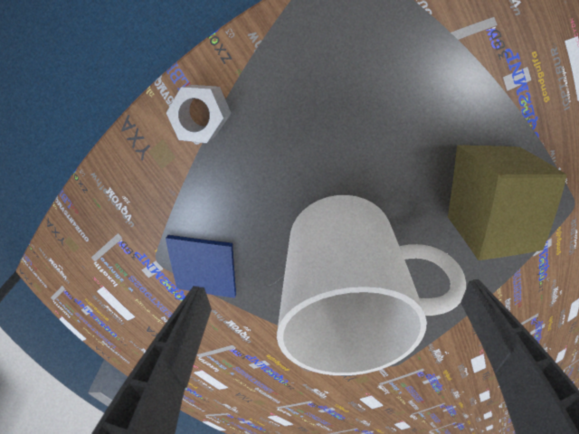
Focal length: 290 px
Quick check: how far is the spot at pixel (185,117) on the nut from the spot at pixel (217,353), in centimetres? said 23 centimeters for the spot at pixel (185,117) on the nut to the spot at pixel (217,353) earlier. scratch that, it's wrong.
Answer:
25.9 centimetres.
